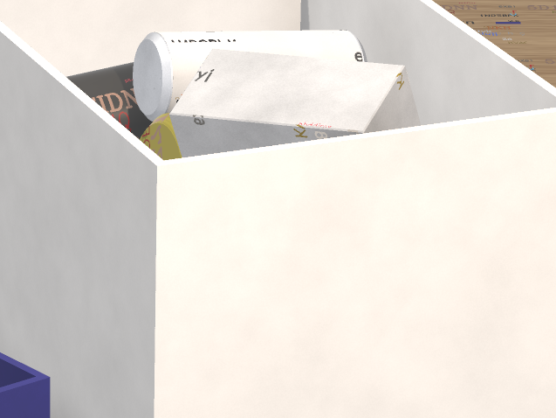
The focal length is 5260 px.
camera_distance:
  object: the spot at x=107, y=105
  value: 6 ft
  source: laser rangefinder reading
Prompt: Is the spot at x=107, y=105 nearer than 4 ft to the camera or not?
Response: no

